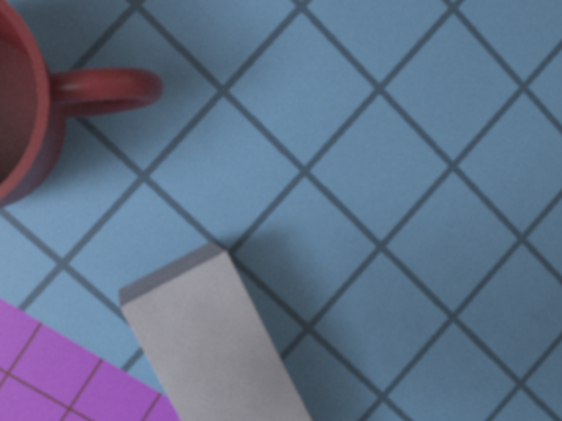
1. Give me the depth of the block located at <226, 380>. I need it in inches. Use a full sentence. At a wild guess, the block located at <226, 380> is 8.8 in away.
In camera coordinates, the block located at <226, 380> has a depth of 10.1 in.
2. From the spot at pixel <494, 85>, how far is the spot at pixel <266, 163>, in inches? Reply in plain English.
Straight-line distance, the spot at pixel <494, 85> to the spot at pixel <266, 163>: 4.5 in.
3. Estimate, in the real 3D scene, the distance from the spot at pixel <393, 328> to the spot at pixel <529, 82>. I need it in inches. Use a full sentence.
The vector from the spot at pixel <393, 328> to the spot at pixel <529, 82> has a length of 5.2 in.
